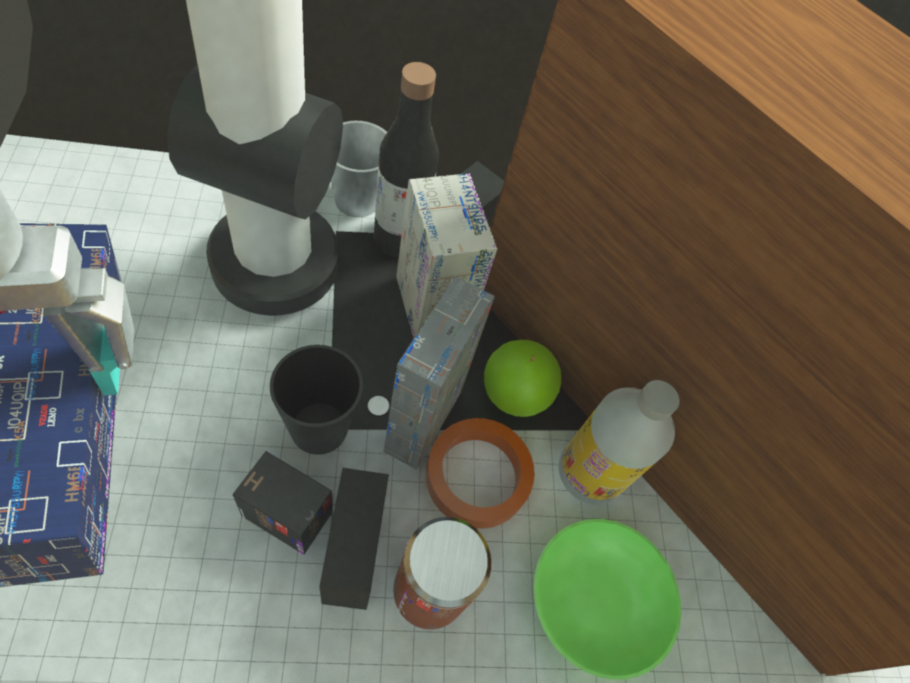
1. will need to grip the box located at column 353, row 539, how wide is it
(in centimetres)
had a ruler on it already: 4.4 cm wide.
4.4
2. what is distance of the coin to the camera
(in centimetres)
77.5
